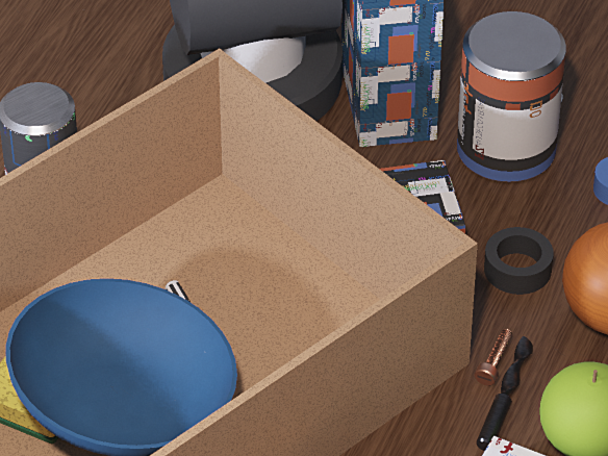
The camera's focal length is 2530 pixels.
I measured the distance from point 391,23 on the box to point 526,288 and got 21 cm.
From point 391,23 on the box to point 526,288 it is 21 cm.
